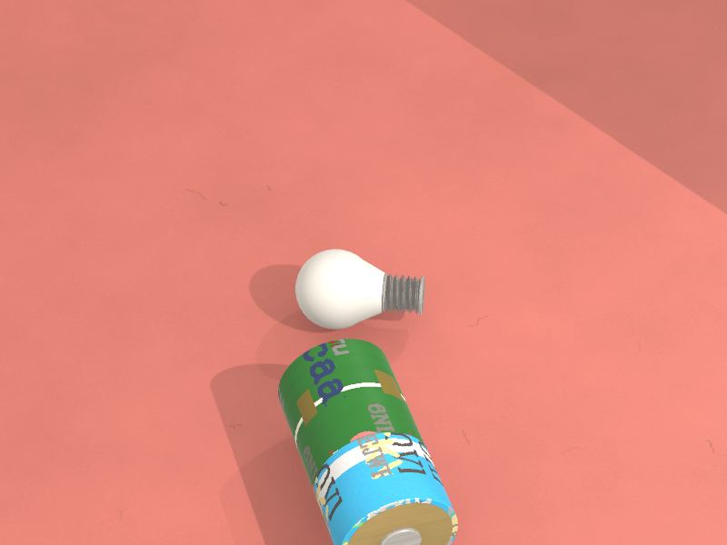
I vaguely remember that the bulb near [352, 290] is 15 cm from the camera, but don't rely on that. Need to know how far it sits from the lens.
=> 60 cm
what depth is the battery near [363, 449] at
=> 54 cm
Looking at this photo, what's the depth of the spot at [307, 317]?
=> 61 cm
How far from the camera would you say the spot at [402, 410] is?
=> 55 cm
